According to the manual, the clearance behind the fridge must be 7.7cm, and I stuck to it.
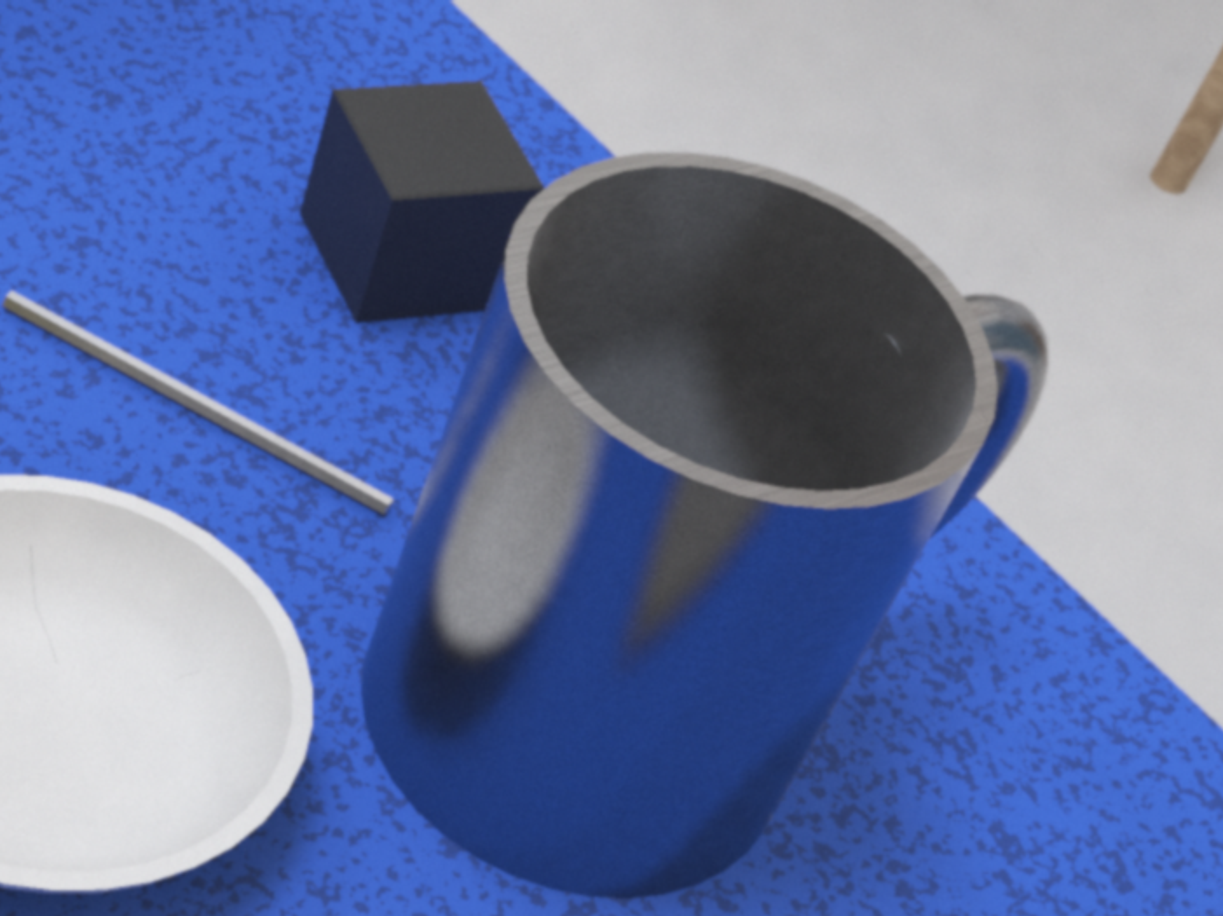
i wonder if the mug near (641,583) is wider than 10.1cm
No
